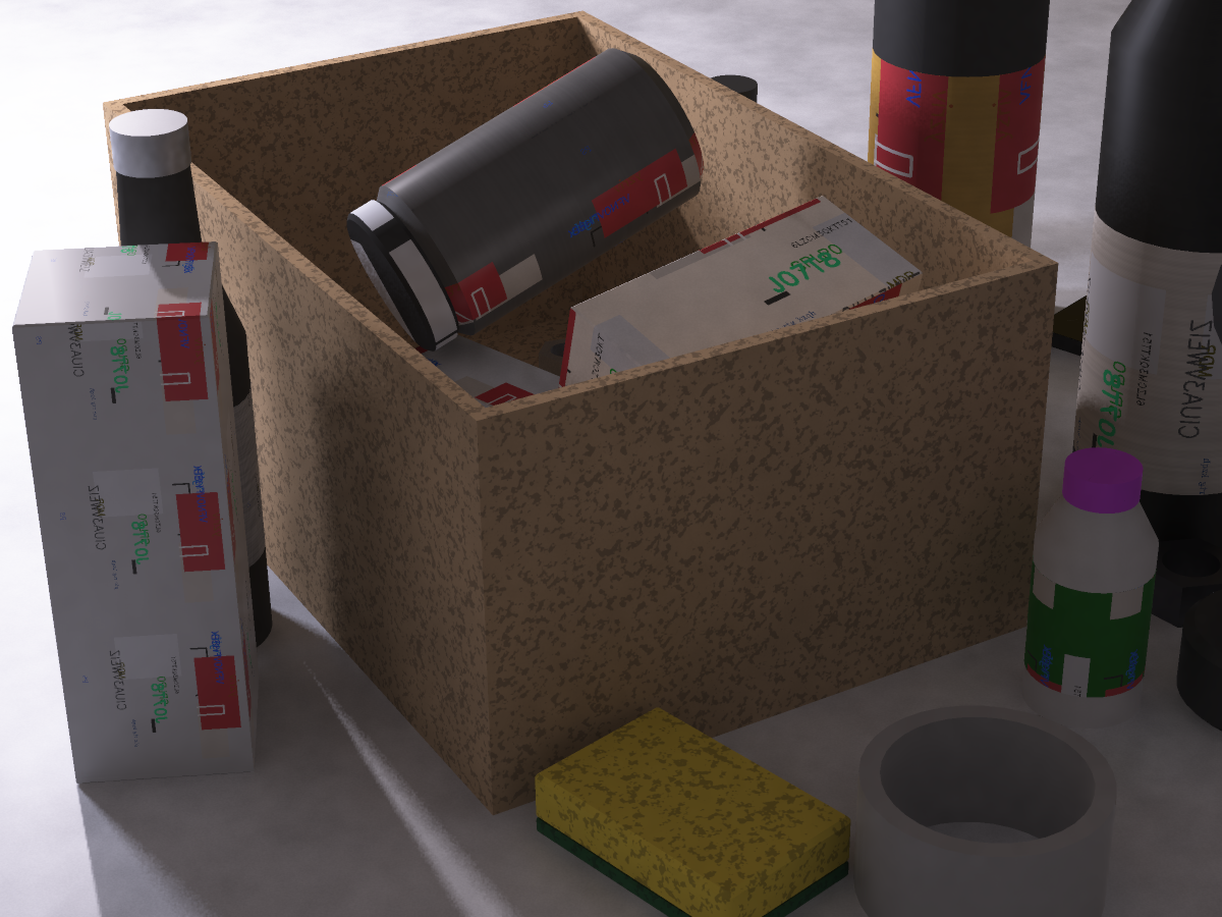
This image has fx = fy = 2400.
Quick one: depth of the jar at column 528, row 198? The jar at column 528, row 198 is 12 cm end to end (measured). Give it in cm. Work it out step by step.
True size = 12.0 cm (your figure)
Edge pixels: (377, 290), (681, 106)
Size in the image = √((681 − 377)² + (290 − 106)²) = 355 px
Distance = focal length × true size ÷ size in the image = 2400 × 12.0 ÷ 355 = 81.1 cm
